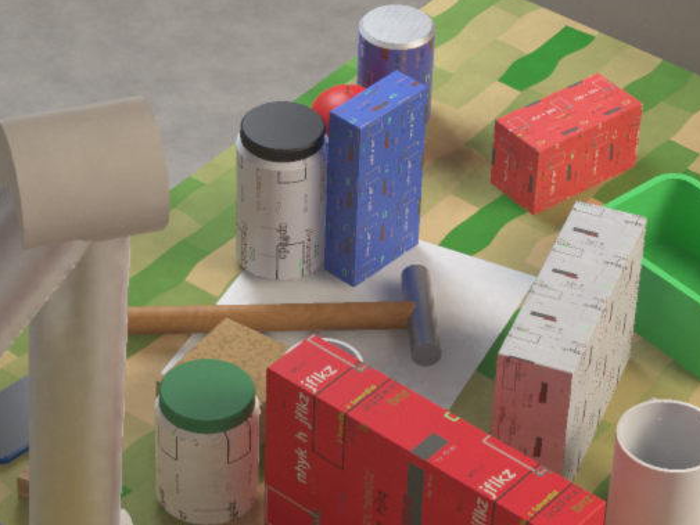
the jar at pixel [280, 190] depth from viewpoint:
2.47 m
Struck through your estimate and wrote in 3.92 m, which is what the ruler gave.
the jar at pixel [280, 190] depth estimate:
3.92 m
